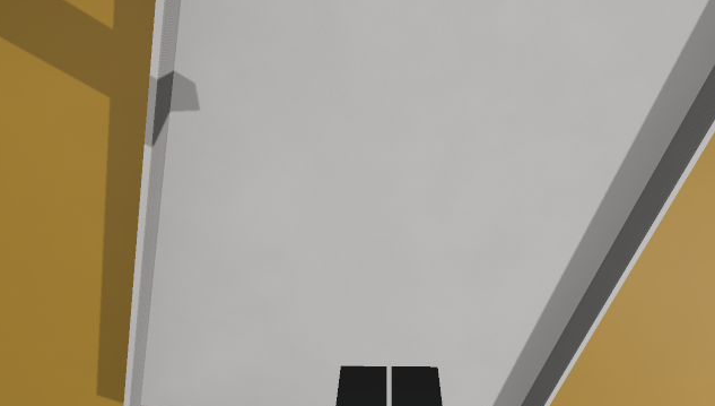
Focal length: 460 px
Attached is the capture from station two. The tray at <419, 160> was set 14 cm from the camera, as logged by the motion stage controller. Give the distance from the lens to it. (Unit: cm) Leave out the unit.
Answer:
14
